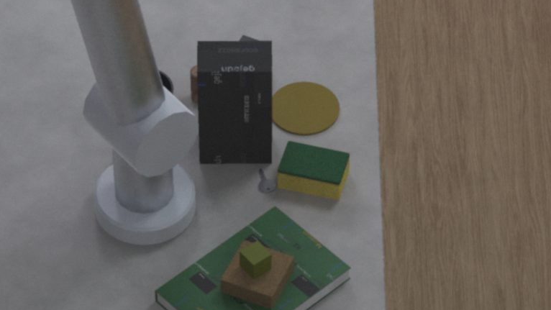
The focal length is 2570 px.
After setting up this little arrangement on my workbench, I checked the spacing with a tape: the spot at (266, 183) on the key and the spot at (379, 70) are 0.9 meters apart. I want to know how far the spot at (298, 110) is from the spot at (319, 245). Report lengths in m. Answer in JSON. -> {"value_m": 0.2}
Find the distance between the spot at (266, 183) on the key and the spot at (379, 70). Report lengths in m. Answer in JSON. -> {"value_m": 0.9}
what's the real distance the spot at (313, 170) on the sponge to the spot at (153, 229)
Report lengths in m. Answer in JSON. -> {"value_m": 0.2}
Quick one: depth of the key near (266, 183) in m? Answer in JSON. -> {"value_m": 2.9}
